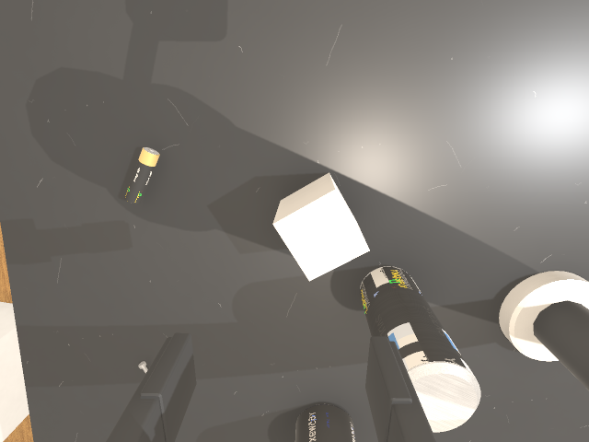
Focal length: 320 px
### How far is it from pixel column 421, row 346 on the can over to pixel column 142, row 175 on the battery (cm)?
roughly 25.4 cm

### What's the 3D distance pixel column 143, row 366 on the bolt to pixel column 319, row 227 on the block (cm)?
roughly 27 cm

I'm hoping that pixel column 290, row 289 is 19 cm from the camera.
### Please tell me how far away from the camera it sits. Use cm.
roughly 32.3 cm

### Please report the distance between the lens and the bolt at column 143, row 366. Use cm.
roughly 35.2 cm

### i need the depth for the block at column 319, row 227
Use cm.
roughly 22.8 cm

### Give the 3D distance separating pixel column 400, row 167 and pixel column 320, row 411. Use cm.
roughly 27.3 cm

